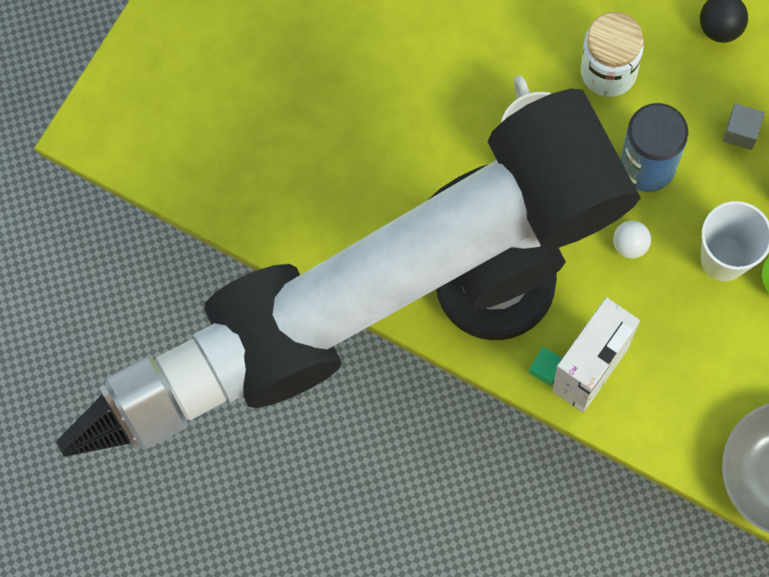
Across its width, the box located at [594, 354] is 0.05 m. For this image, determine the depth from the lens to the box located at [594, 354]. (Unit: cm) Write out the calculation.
Physical size ≈ 5.0 cm (given)
Edges: (575, 341), (614, 368)
Size in the image = √((614 - 575)² + (368 - 341)²) = 47 px
Focal length ≈ 1470 px
Distance = focal length × physical size / size in the image = 1470 × 5.0 / 47 = 156.4 cm
